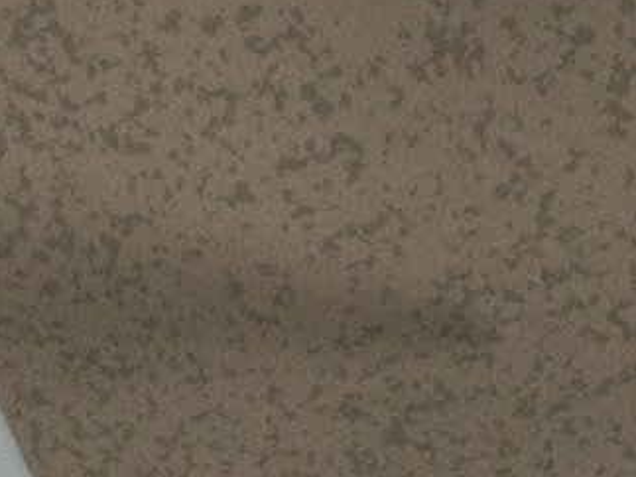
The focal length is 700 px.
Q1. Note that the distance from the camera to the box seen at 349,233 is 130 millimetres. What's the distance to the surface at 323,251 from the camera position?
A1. about 132 millimetres

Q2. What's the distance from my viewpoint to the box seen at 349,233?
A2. 130 millimetres

